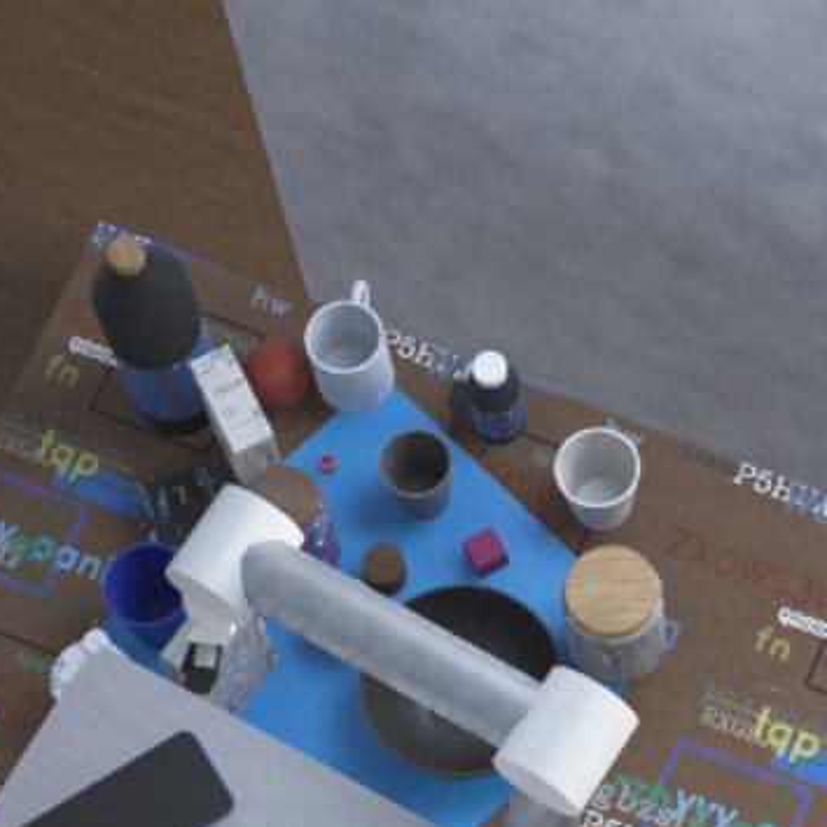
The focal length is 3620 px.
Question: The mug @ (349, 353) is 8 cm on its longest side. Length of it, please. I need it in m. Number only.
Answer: 0.08

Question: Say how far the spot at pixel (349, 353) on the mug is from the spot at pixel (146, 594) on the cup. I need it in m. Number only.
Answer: 0.23

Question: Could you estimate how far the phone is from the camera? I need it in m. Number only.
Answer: 1.97

